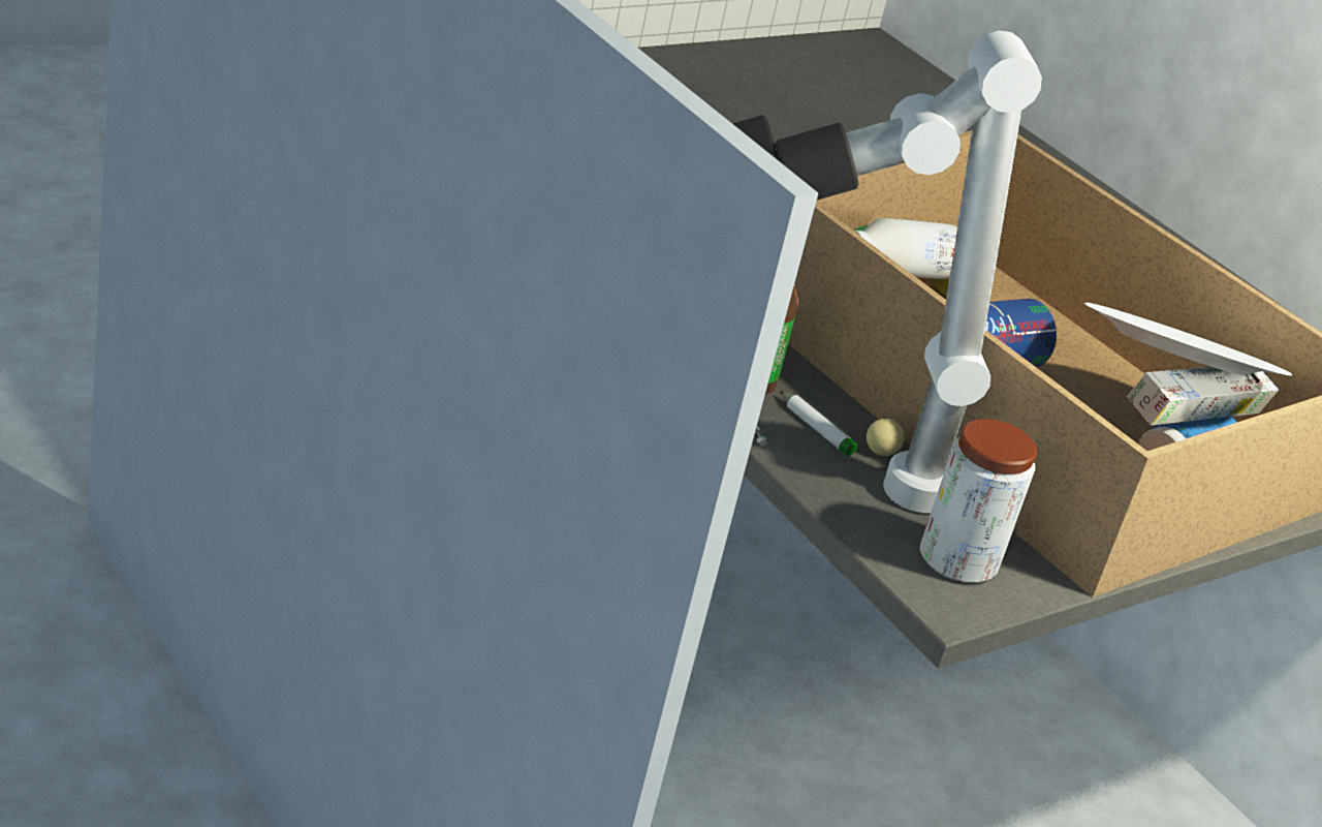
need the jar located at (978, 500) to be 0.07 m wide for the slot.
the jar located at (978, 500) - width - 0.08 m
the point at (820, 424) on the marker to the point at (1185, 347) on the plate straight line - 0.38 m
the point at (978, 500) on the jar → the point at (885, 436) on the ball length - 0.21 m
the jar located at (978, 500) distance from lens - 1.88 m
